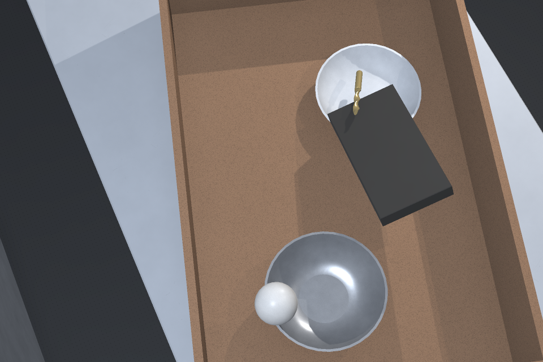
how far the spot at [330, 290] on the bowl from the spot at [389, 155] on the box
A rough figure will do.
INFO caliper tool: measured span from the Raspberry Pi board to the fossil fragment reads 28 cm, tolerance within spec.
19 cm
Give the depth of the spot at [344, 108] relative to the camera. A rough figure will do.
119 cm
